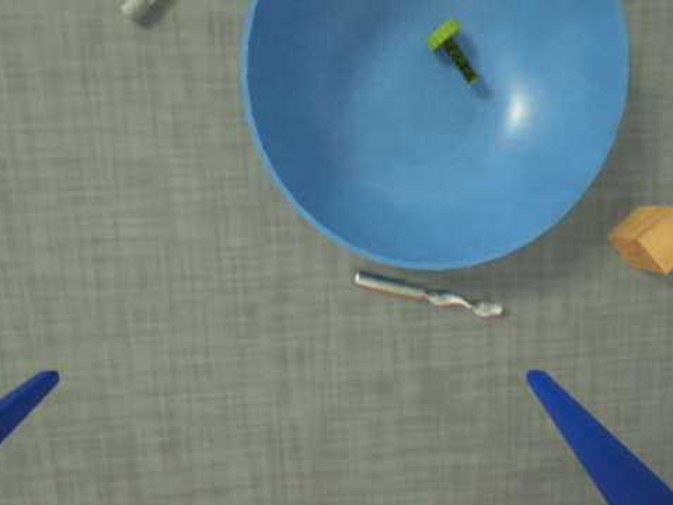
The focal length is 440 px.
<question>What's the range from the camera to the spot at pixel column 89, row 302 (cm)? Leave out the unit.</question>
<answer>26.3</answer>
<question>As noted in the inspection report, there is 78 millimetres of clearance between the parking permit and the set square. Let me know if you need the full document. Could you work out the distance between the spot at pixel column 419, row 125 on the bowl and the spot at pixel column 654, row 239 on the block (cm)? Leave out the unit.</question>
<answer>14.9</answer>
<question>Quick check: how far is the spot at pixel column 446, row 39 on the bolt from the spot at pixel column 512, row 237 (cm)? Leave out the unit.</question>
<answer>11.3</answer>
